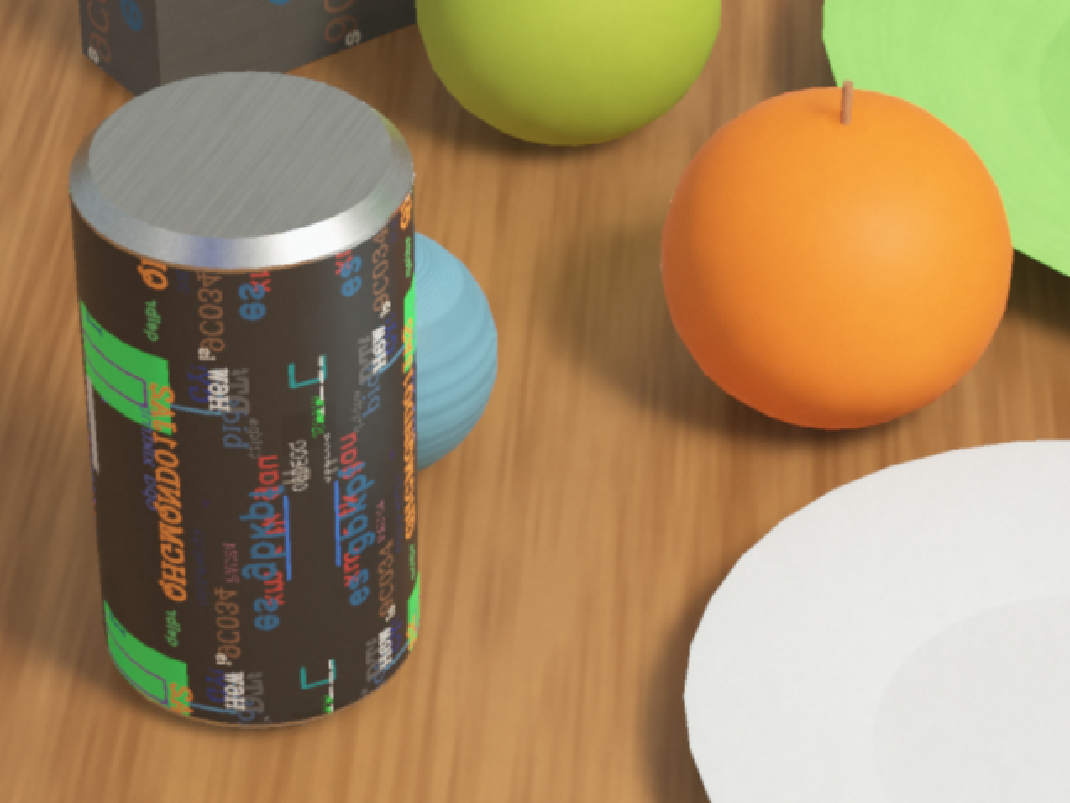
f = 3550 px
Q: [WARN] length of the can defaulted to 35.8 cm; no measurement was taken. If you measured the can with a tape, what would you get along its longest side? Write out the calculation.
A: Depth ≈ 70.8 cm
Endpoints: (240, 72), (248, 727)
Apparent size = √((248 - 240)² + (727 - 72)²) = 655 px
Actual size = depth · apparent size / focal length = 70.8 · 655 / 3550 = 13.1 cm
